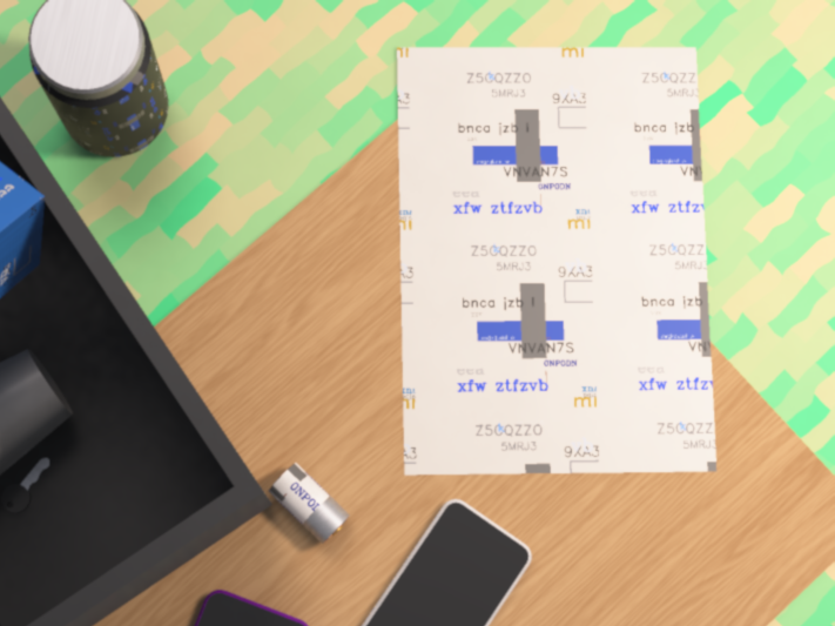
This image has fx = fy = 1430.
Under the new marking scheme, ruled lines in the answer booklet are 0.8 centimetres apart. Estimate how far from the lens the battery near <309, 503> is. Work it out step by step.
Actual size ≈ 2.5 cm
Endpoints: (295, 517), (323, 490)
Apparent size = √((323 − 295)² + (517 − 490)²) = 39 px
Depth = focal length × actual size / apparent size = 1430 × 2.5 / 39 = 91.7 cm
